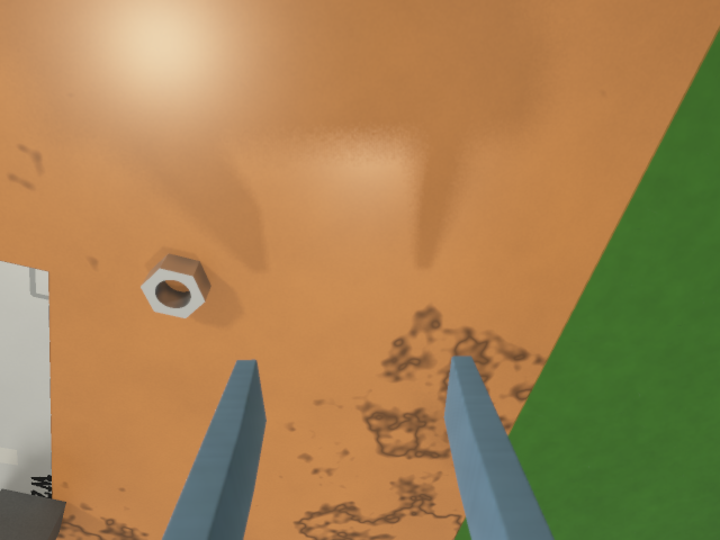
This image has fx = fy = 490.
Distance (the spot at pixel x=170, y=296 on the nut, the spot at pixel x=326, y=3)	9.3 cm
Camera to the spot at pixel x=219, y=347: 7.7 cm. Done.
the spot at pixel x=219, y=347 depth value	7.7 cm
